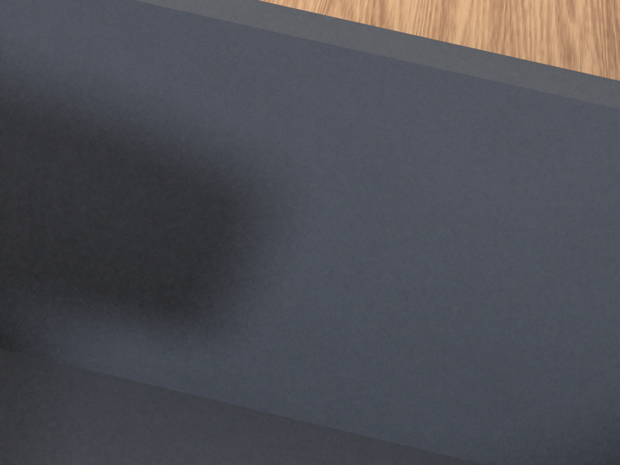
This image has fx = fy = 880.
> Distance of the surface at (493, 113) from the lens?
~18 cm.
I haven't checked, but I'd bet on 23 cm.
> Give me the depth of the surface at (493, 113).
~18 cm.
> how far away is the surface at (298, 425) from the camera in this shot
~30.6 cm.
